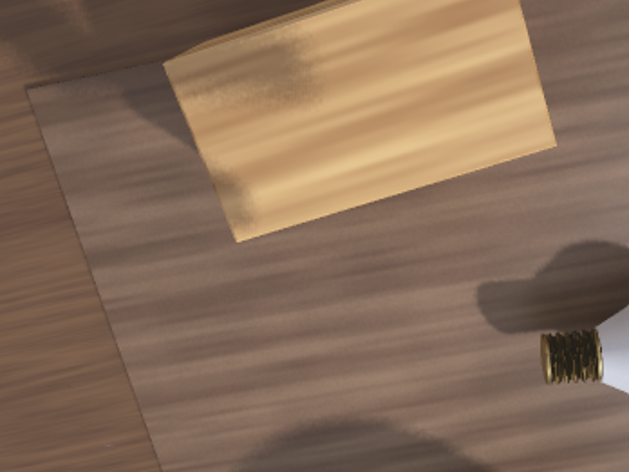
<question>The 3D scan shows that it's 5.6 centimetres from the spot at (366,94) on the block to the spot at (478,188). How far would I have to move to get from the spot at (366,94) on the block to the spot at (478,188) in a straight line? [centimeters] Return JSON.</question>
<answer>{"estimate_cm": 5.6}</answer>
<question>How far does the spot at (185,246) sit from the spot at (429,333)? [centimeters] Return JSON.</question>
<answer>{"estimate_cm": 7}</answer>
